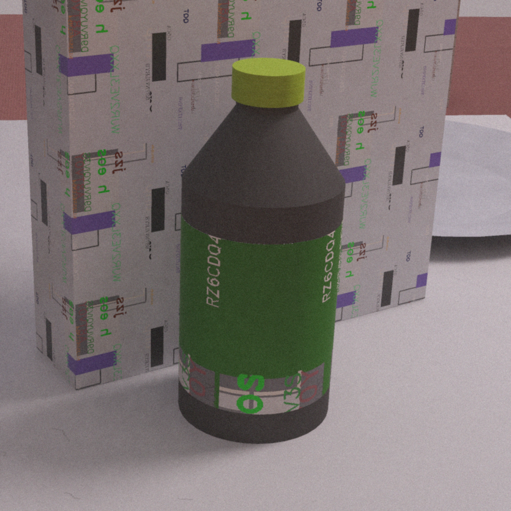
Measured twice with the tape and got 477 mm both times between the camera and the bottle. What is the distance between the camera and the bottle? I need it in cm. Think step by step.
Distance from the camera ~ 47.7 cm (your figure)
Answer: 47.7 cm
